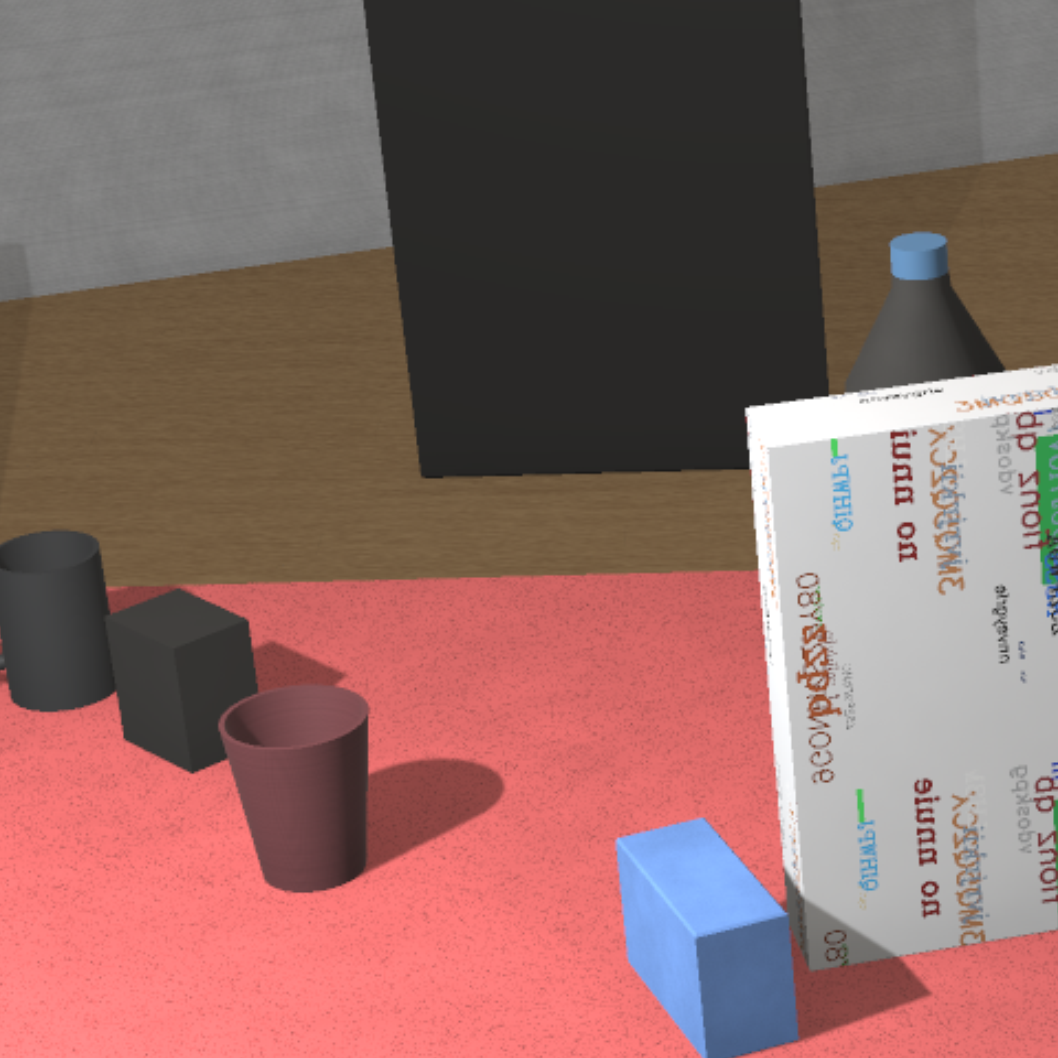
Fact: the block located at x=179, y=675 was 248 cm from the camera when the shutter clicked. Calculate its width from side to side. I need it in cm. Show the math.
Depth ≈ 248.0 cm (as stated)
Edge pixels: (118, 691), (253, 670)
Apparent span = √((253 - 118)² + (691 - 670)²) = 137 px
Focal length ≈ 4030 px
Real span = depth × apparent span / focal length = 248.0 × 137 / 4030 = 8.4 cm
